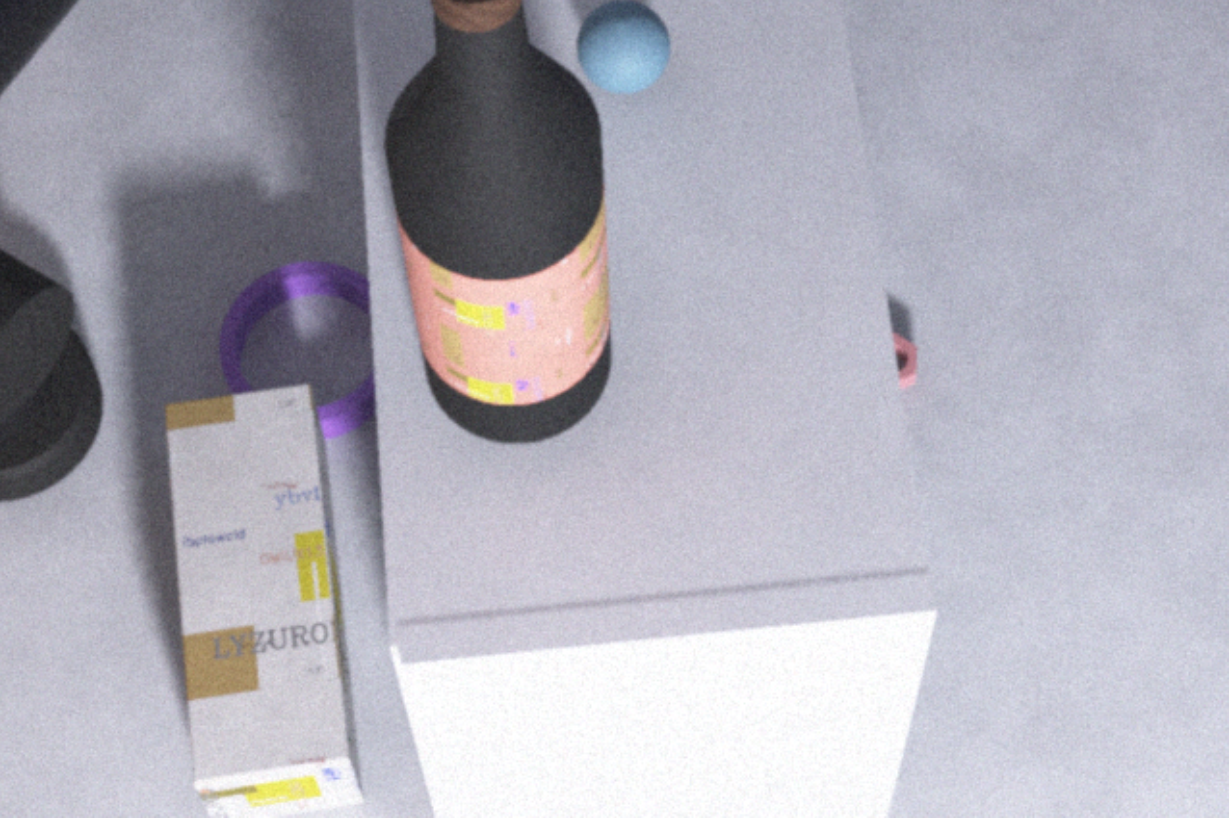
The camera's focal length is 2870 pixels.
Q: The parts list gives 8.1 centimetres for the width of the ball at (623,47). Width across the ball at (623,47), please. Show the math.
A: Physical span ≈ 8.1 cm (from the question)
No estimate is needed, so the answer is 8.1 cm.
